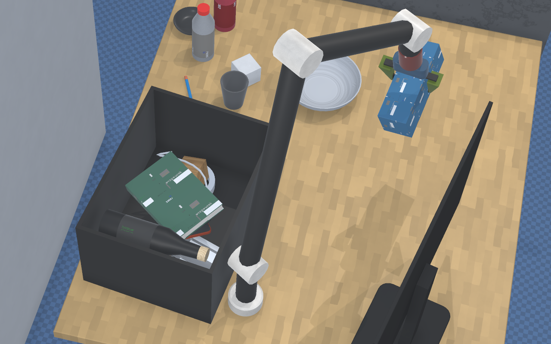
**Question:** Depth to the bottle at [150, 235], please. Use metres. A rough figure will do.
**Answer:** 2.5 m.

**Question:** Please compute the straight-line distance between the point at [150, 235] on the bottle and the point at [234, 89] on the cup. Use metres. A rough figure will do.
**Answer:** 0.6 m.

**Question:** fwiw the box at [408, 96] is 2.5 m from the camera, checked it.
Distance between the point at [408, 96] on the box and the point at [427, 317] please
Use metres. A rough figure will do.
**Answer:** 0.5 m.

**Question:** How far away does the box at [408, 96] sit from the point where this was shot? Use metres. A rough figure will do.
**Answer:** 2.5 m.

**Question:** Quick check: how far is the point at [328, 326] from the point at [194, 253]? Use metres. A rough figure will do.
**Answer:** 0.4 m.

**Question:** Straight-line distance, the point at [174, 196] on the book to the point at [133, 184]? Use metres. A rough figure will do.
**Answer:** 0.1 m.

